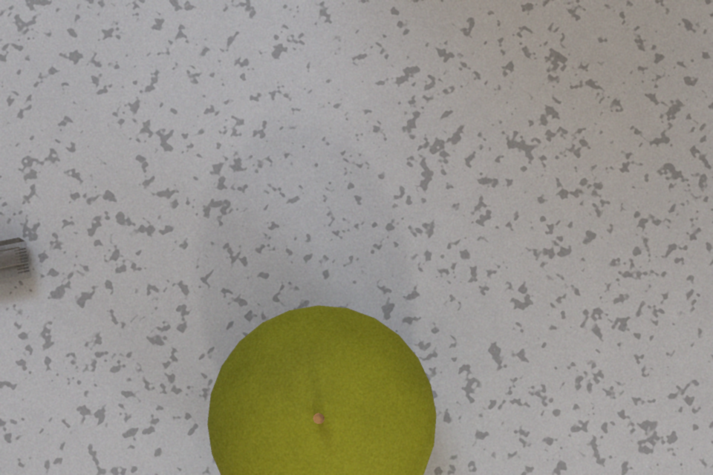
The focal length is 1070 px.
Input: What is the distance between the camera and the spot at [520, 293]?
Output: 32.9 centimeters
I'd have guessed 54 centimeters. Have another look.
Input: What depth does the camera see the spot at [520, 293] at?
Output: 32.9 centimeters
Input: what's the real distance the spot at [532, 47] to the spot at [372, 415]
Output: 14 centimeters
